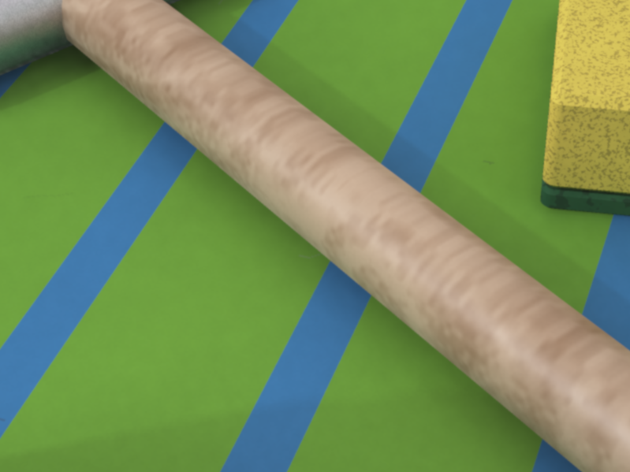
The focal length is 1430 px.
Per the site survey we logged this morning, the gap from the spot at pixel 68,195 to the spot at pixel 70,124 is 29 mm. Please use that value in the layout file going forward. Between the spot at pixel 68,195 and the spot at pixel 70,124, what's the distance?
29 mm
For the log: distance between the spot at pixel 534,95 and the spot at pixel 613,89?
Approximately 57 mm
